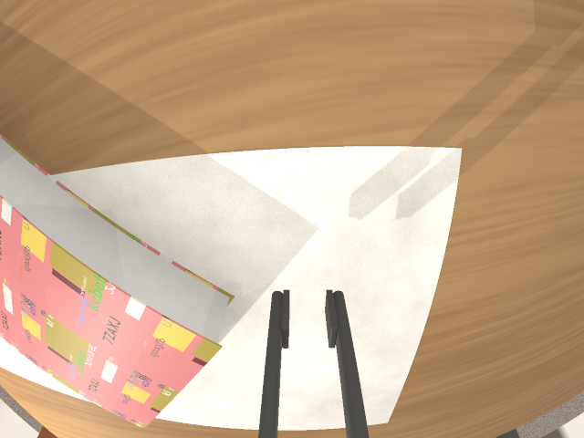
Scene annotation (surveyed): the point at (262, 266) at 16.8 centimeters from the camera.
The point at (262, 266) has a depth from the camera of 16.8 centimeters.
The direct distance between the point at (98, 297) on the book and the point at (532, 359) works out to 39.5 centimeters.
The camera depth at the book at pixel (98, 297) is 12.9 centimeters.
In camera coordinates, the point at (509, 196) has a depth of 14.8 centimeters.
